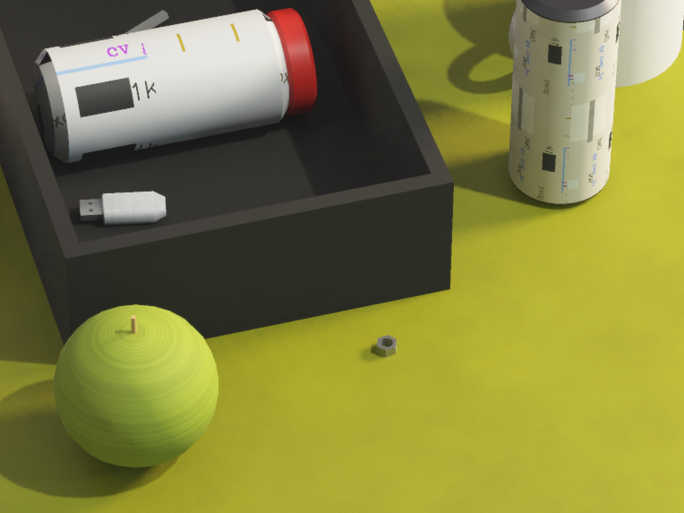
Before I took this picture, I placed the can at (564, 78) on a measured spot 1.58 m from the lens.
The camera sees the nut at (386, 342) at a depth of 1.57 m.
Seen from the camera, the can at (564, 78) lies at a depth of 1.58 m.
